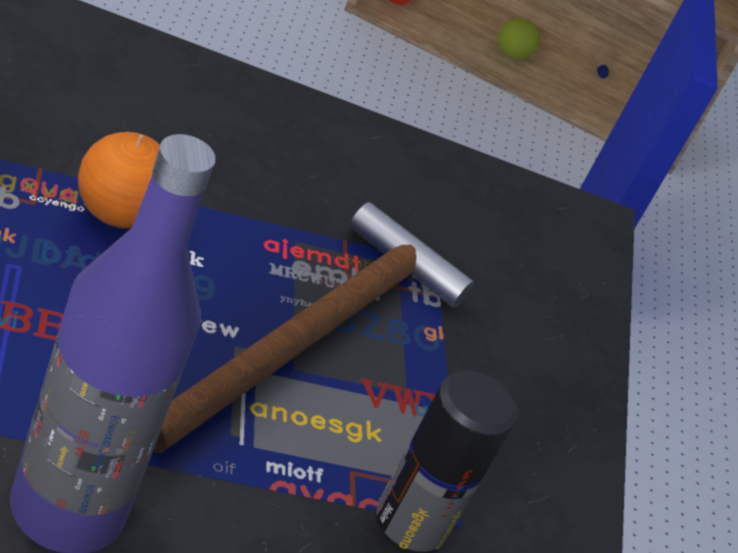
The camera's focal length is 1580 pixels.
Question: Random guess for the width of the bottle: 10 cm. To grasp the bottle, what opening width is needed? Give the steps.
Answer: Depth ≈ 89.5 cm
Edges: (62, 320), (183, 366)
Apparent size = √((183 - 62)² + (366 - 320)²) = 129 px
Real size = depth · apparent size / focal length = 89.5 · 129 / 1580 = 7.3 cm
